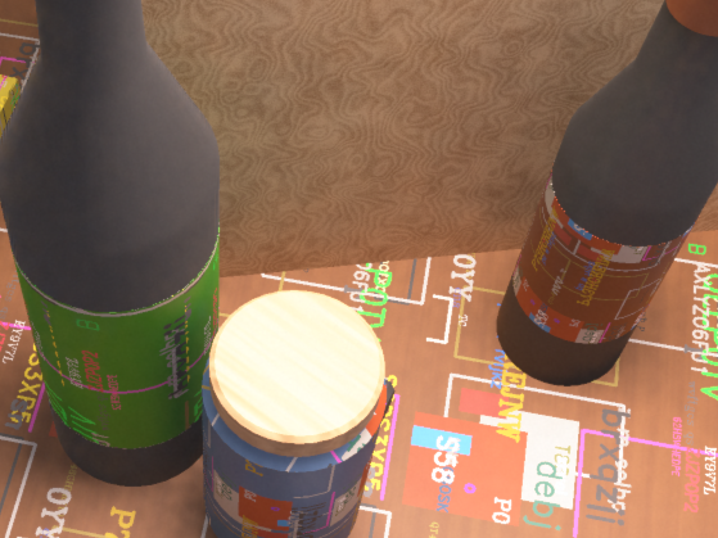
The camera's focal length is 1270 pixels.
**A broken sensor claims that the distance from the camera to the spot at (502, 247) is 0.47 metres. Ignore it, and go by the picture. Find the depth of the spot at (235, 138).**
About 0.538 metres

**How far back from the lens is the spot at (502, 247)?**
About 0.647 metres

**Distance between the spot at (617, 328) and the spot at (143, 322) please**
About 0.225 metres

